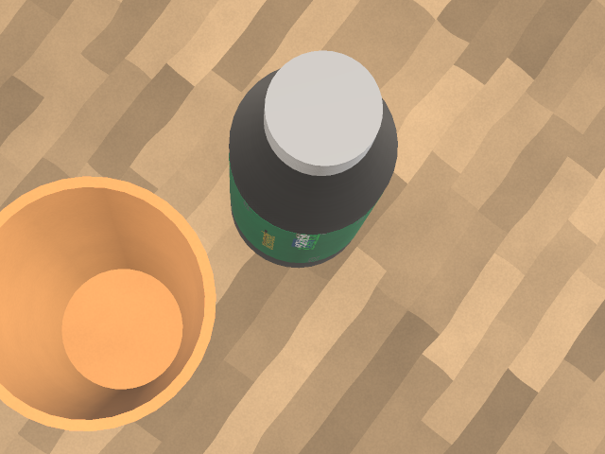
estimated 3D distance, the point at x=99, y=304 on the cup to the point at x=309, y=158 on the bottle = 15.1 cm
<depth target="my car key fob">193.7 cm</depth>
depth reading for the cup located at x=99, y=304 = 43.6 cm
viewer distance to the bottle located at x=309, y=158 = 31.1 cm
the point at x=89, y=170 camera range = 44.7 cm
